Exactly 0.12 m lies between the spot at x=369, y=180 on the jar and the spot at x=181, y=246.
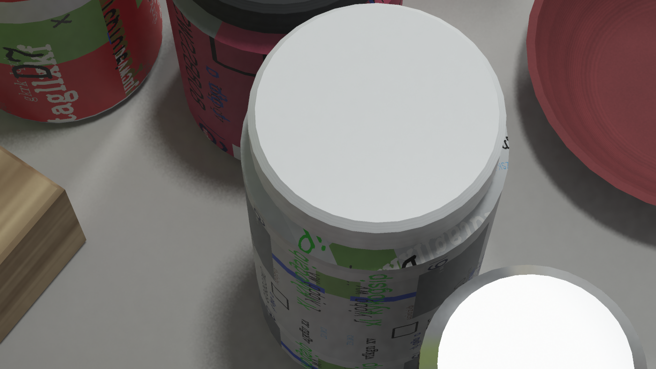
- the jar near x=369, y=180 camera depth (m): 0.27
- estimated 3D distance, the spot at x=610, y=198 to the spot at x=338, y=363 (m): 0.1
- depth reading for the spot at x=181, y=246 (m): 0.38
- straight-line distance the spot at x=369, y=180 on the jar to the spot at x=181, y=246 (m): 0.12
